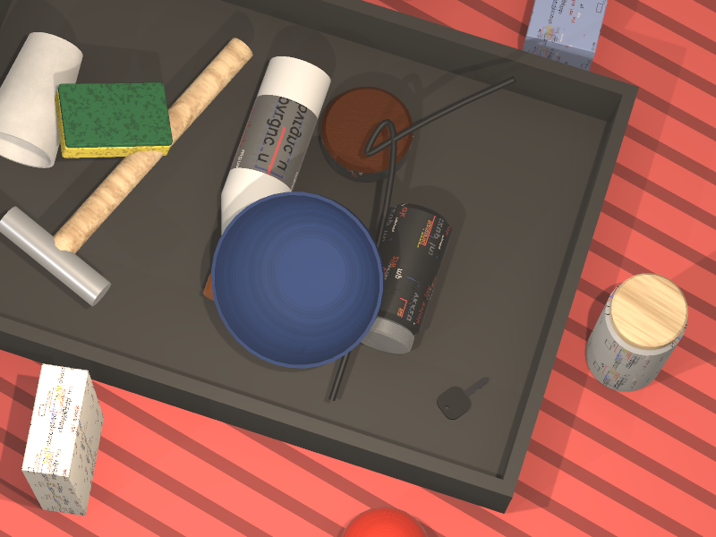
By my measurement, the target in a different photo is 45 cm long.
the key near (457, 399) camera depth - 200 cm
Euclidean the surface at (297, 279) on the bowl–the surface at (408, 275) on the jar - 10 cm
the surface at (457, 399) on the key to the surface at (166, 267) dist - 29 cm
